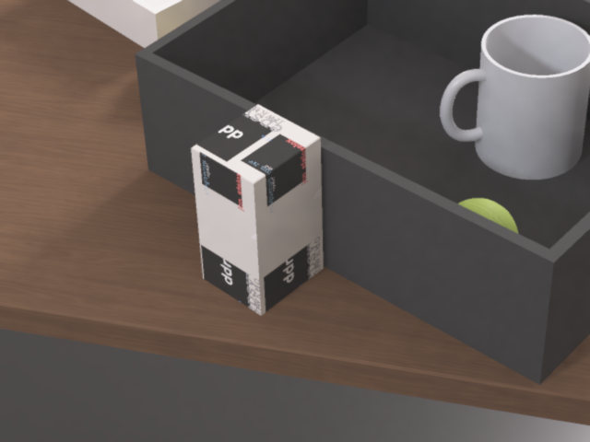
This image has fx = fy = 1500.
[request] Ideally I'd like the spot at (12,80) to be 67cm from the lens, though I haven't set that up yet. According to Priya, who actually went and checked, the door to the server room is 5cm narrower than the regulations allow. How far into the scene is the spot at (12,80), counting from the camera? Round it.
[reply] The camera is separated from the spot at (12,80) by 140cm.
